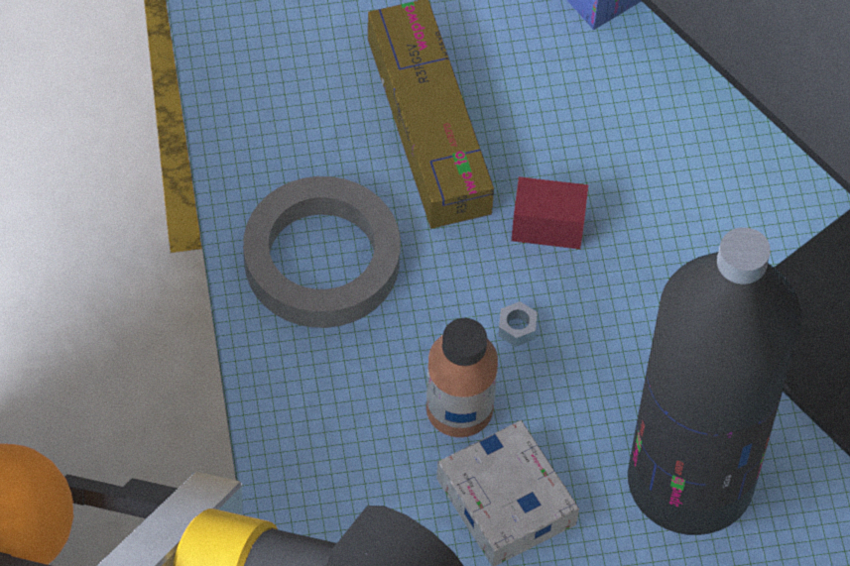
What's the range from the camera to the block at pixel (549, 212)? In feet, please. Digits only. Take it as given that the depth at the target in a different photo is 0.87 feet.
6.9
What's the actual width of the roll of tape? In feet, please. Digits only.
0.4
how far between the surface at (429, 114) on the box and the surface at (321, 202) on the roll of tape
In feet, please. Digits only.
0.3
